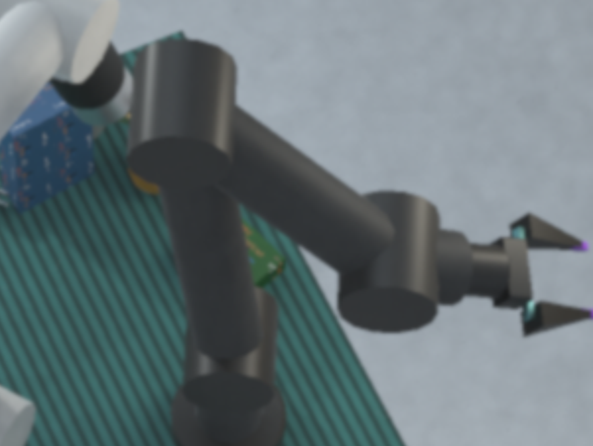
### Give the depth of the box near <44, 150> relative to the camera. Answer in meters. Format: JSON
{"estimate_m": 3.32}

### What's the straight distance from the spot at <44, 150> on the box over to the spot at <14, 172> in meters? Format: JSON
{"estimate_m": 0.04}

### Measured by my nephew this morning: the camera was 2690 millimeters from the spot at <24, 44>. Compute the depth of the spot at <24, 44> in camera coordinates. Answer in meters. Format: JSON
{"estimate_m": 2.69}

